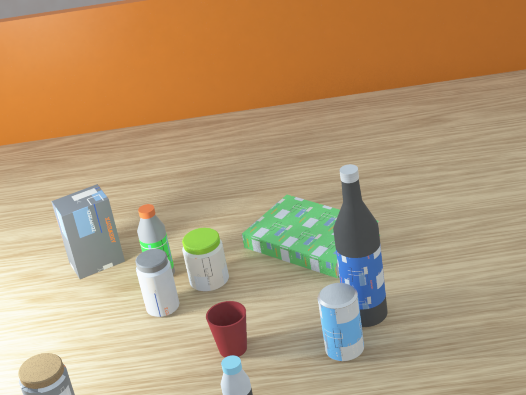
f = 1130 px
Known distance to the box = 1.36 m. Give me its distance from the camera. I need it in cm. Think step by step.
Depth = 136.0 cm (from the question)
Answer: 136.0 cm
